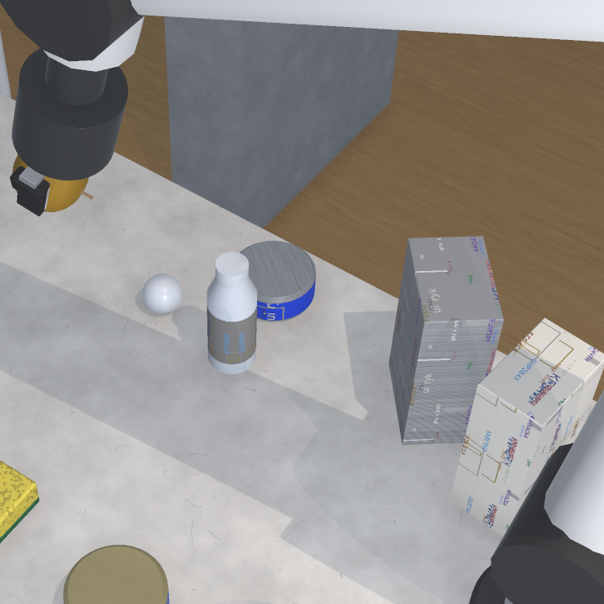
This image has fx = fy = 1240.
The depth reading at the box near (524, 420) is 0.965 meters.
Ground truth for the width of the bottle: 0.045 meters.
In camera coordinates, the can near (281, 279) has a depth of 1.231 meters.
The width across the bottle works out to 0.045 meters.
